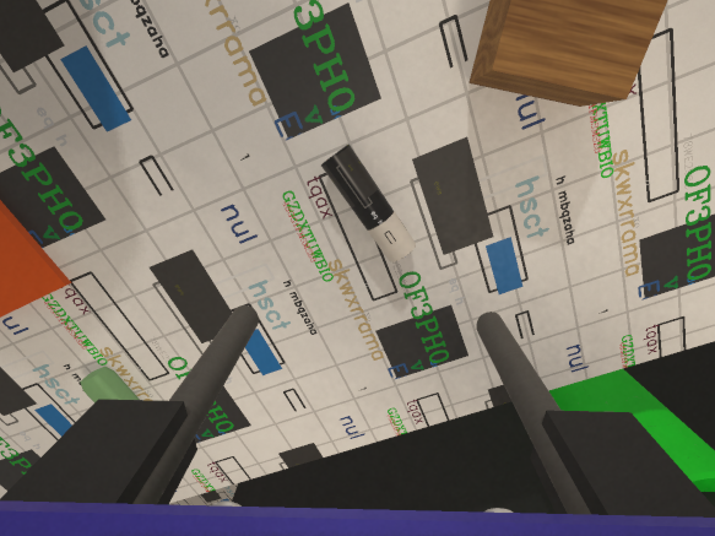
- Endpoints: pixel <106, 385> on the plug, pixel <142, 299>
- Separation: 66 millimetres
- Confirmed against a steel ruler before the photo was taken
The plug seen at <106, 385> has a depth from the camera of 224 millimetres.
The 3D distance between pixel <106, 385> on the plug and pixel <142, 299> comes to 66 millimetres.
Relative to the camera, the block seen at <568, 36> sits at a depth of 129 millimetres.
